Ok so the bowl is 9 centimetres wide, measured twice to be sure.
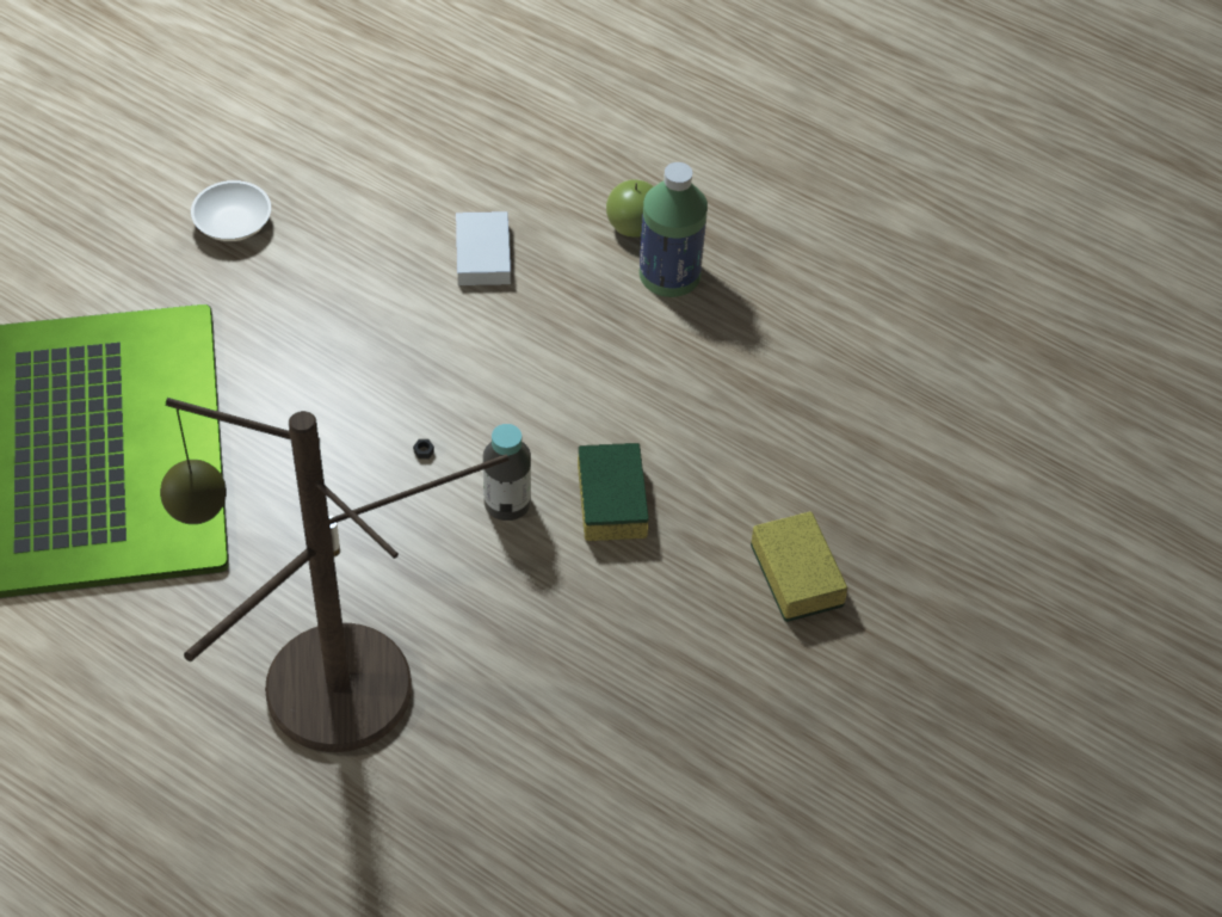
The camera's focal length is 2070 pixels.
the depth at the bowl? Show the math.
Actual span = 9.0 cm (your figure)
Edges: (191, 210), (270, 210)
Span in pixels = 270 - 191 = 79 px
Depth = focal length * actual span / span in pixels = 2070 * 9.0 / 79 = 235.8 cm
